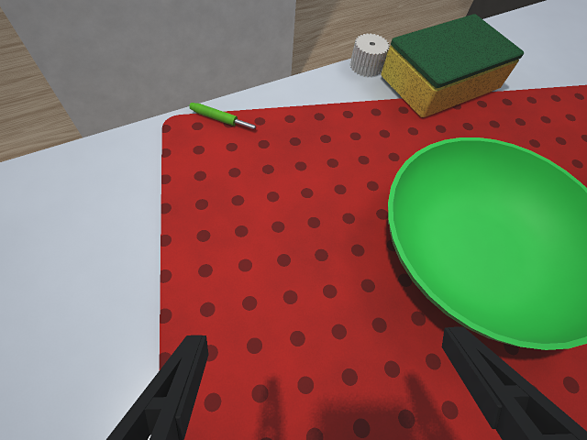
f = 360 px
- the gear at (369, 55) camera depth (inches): 12.5
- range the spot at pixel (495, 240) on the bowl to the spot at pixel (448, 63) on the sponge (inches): 5.8
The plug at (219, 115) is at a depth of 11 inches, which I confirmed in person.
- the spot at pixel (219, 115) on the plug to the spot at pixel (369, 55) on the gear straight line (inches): 5.5
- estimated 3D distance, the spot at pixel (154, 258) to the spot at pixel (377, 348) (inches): 5.7
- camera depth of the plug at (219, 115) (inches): 11
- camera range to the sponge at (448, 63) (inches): 11.1
